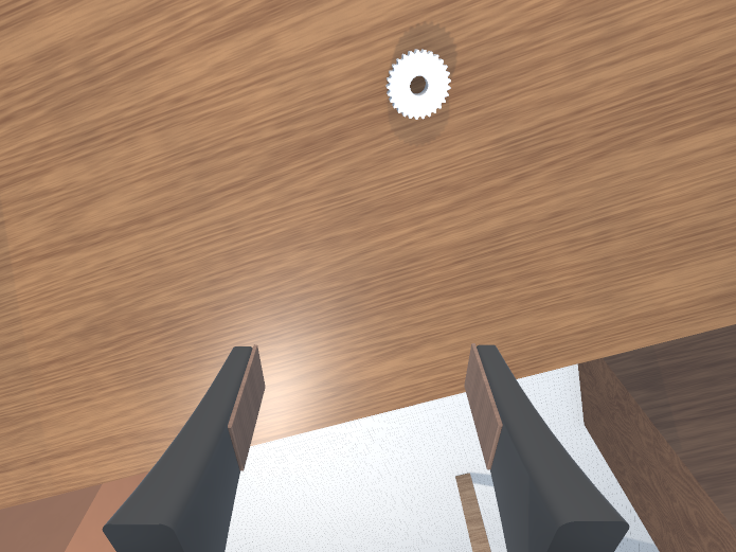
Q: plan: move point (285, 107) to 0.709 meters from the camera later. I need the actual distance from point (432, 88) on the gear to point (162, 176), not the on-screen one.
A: 0.239 meters
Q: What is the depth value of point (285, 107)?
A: 0.335 meters
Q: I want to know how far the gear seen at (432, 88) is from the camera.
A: 0.32 meters
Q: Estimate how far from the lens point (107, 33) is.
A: 0.305 meters
